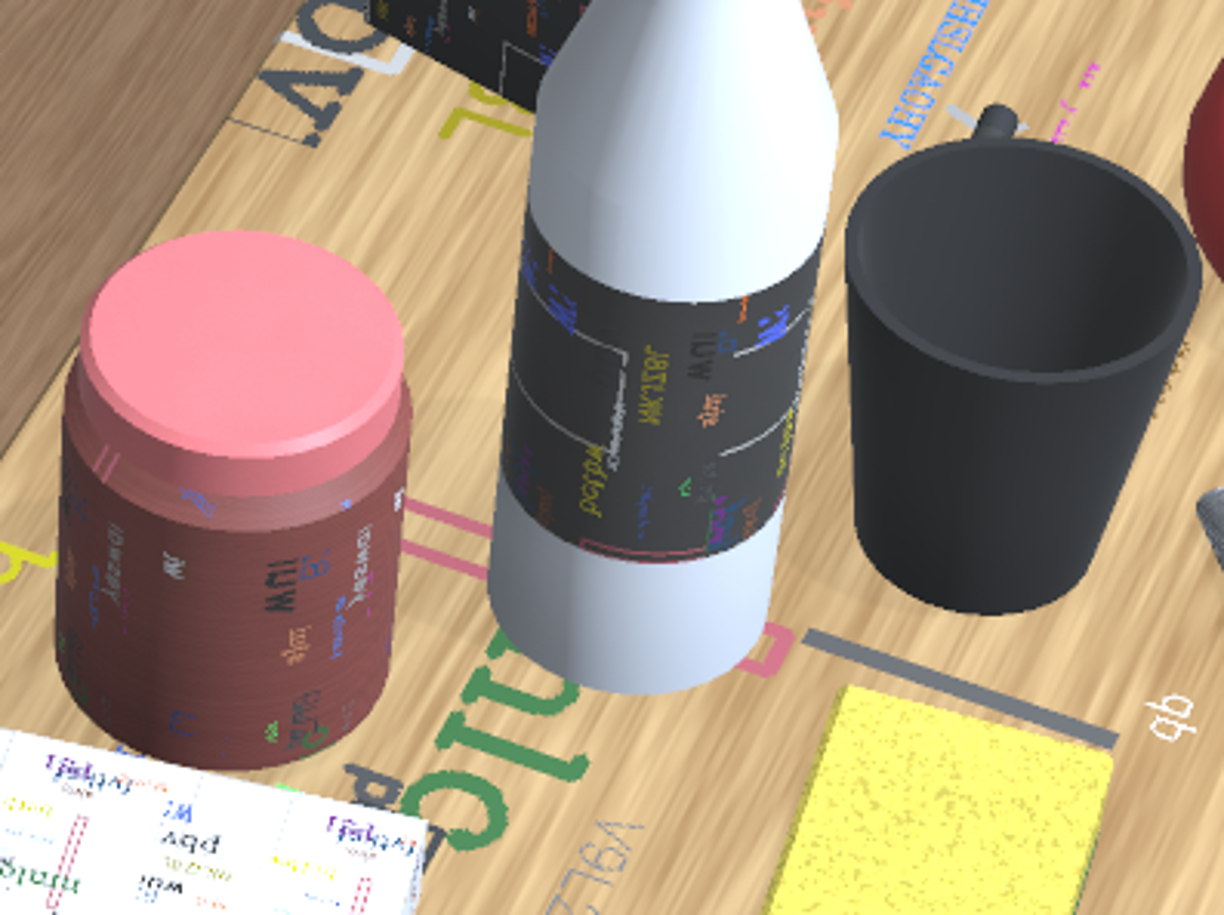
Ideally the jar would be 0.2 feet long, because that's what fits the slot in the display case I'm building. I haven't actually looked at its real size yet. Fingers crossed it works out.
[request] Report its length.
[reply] 0.4 feet
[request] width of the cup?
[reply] 0.2 feet
